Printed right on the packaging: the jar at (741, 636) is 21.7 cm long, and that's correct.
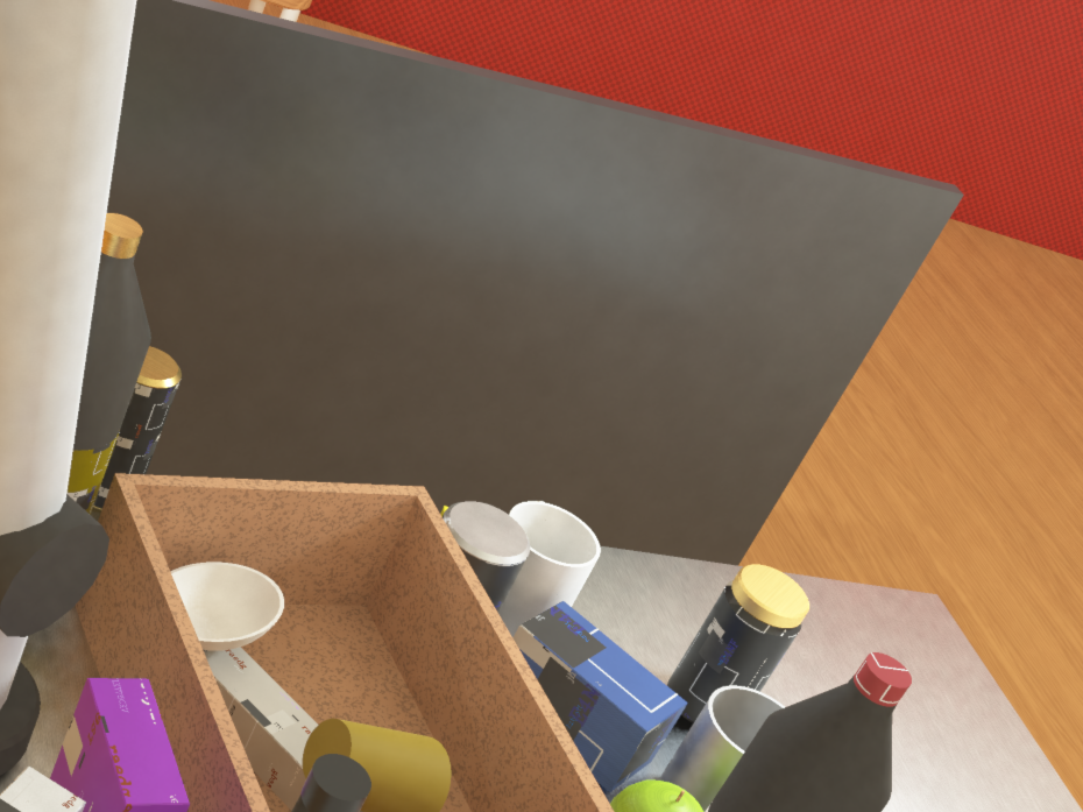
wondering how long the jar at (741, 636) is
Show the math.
True size = 21.7 cm, as given
There's nothing to calculate: the length is 21.7 cm.
